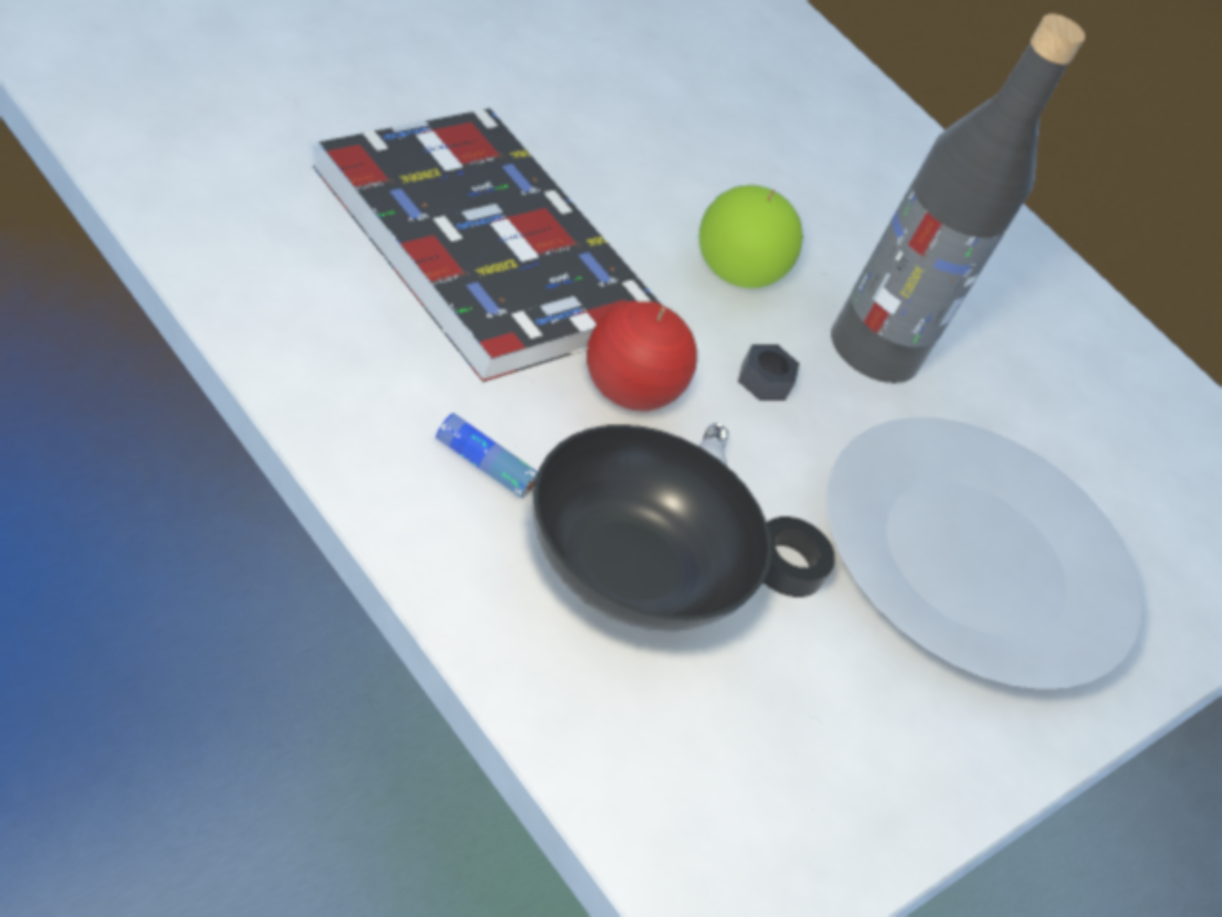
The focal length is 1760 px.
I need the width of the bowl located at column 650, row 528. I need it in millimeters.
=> 154 mm
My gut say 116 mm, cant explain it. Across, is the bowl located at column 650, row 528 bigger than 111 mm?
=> yes
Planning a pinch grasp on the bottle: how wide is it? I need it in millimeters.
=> 73 mm
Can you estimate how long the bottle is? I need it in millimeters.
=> 303 mm
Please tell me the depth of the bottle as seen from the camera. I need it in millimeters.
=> 1227 mm
